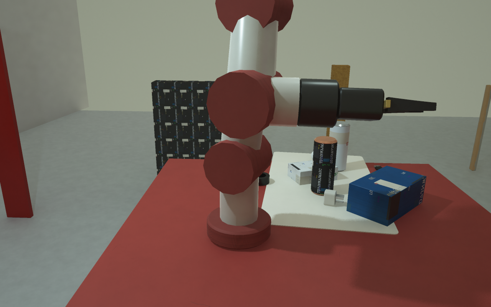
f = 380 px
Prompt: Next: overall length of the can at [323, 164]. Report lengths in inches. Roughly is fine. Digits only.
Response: 6

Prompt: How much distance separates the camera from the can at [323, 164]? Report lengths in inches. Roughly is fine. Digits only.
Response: 35

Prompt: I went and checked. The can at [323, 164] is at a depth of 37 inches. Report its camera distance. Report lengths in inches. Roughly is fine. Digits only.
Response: 37

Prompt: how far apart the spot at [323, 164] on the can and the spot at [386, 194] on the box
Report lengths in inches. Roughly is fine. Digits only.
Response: 7

